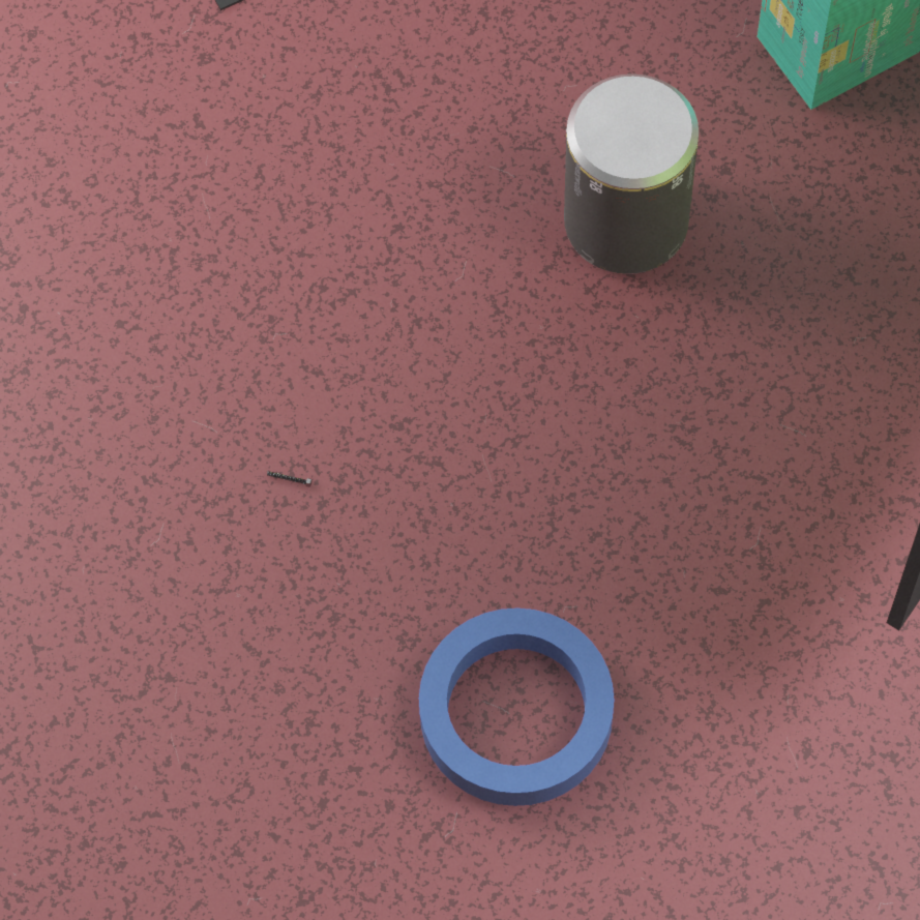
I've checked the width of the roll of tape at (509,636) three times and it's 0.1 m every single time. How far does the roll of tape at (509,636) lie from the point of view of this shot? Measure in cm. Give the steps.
True size = 10.0 cm (from the question)
Edges: (419, 707), (613, 707)
Size in the image = 613 - 419 = 194 px
Focal length: about 2830 px
Distance = focal length * true size / size in the image = 2830 * 10.0 / 194 = 145.9 cm
